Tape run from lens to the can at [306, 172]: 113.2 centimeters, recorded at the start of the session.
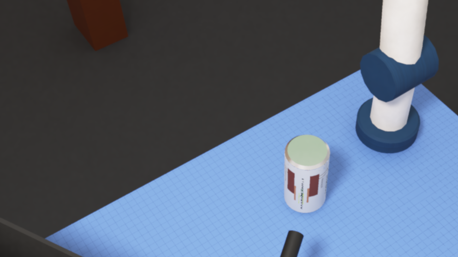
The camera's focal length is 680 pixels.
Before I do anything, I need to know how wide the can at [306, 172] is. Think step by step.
Depth = 113.2 cm, as given
Opposite edges: (284, 173), (327, 174)
Size in the image = √((327 - 284)² + (174 - 173)²) = 43 px
Actual size = depth × size in the image / focal length = 113.2 × 43 / 680 = 7.2 cm
